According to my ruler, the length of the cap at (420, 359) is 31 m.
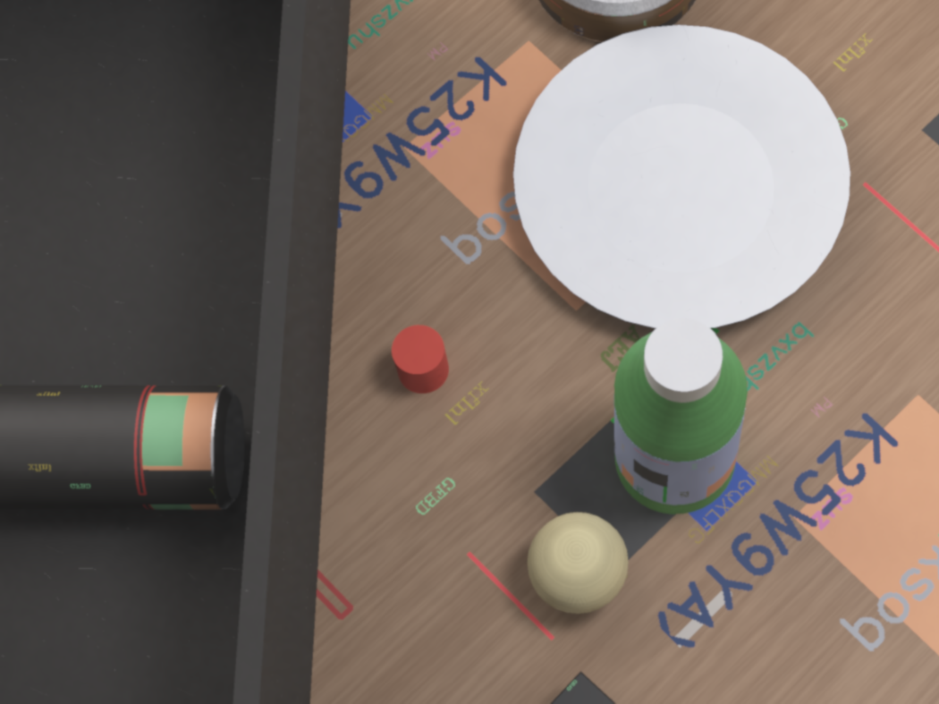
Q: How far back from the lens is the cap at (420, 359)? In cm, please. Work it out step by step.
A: 31 m can't be right, so I'll go by the picture.
Actual size ~ 3.1 cm
Endpoints: (411, 327), (430, 392)
Size in the image = sqrt((430 - 411)**2 + (392 - 327)**2) = 68 px
Focal length ~ 2030 px
Depth = focal length * actual size / size in the image = 2030 * 3.1 / 68 = 92.5 cm
